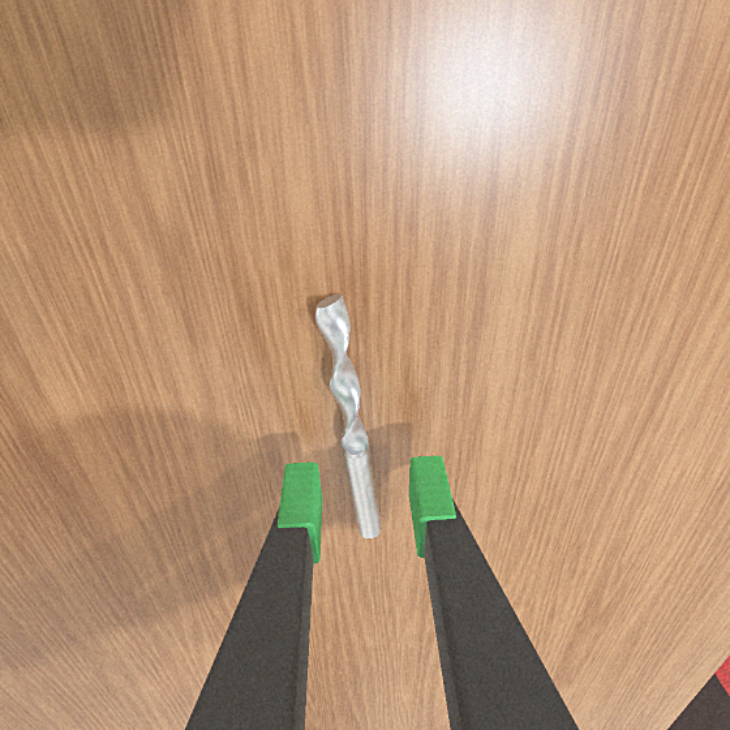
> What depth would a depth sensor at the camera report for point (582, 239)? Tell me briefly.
Around 0.115 metres.
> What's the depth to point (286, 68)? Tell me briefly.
I'd estimate 0.09 metres.
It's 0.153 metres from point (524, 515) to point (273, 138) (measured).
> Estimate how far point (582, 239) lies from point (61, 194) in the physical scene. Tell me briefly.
It comes to 0.121 metres.
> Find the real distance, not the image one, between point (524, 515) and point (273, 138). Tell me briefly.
I'll go with the given 0.153 metres.
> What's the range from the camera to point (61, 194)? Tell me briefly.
That's 0.099 metres.
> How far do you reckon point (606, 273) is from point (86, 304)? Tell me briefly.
0.133 metres
